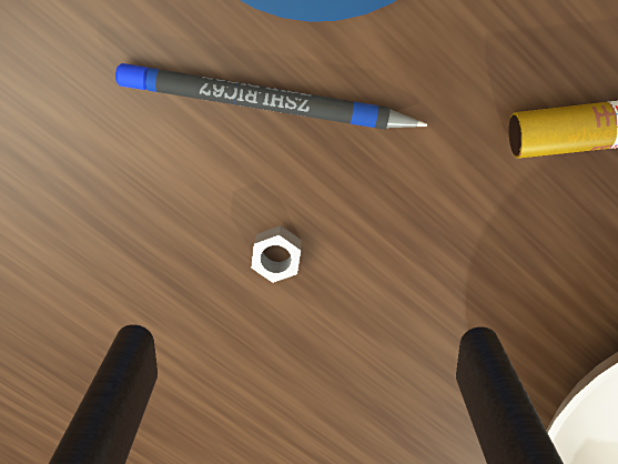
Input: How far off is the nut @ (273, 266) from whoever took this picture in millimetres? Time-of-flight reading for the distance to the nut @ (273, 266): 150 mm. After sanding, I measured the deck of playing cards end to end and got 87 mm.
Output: The depth at the nut @ (273, 266) is 150 mm.
